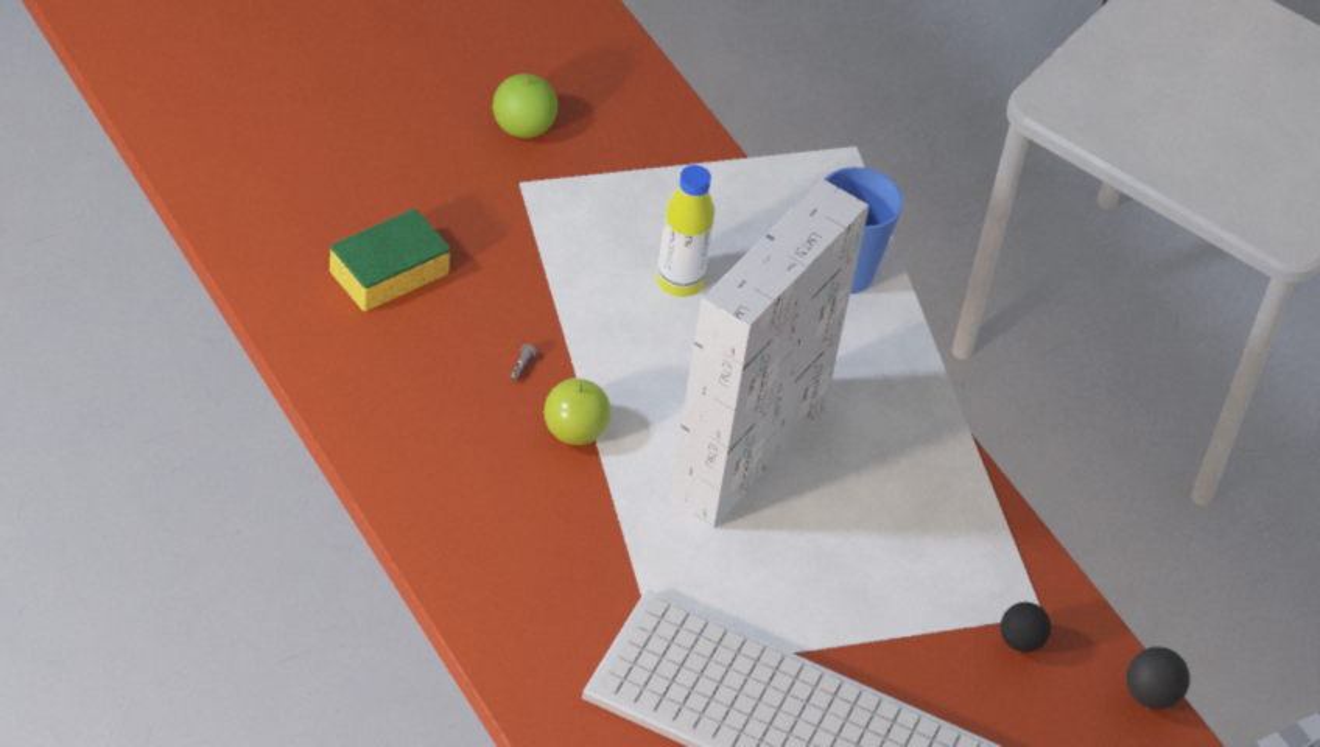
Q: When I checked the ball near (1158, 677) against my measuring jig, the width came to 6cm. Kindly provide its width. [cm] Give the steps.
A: Physical size ≈ 6.0 cm (your figure)
Answer: 6.0 cm
